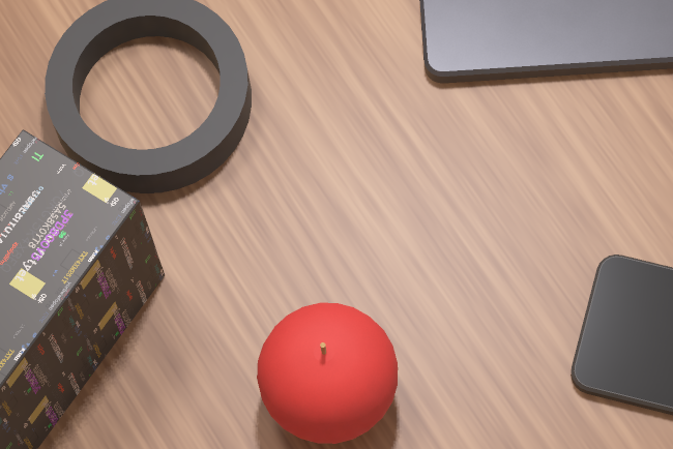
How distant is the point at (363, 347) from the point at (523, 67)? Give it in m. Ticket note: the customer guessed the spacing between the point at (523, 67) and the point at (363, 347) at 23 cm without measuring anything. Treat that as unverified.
0.192
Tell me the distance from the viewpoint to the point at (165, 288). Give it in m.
1.172
